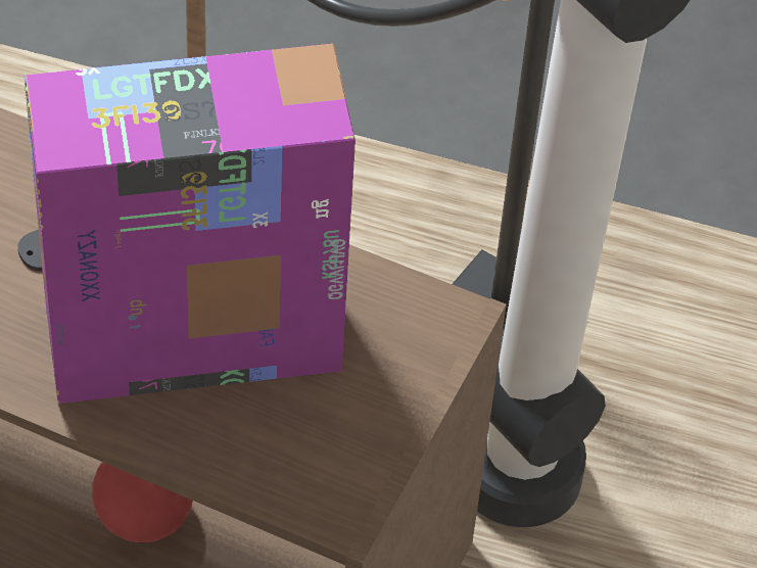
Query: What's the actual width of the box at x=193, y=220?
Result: 0.16 m
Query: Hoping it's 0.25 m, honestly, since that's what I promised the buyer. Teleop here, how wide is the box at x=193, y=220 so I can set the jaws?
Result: 0.16 m
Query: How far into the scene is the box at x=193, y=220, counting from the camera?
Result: 1.32 m
